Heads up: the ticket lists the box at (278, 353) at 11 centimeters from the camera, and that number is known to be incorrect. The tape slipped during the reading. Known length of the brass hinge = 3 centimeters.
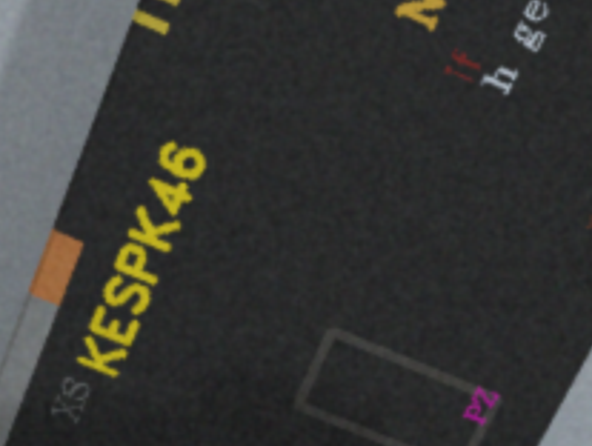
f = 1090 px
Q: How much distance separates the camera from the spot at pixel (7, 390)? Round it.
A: approx. 15 centimeters
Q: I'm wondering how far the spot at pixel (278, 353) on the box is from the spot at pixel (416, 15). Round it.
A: approx. 5 centimeters
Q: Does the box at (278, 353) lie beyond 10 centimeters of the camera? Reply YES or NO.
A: YES
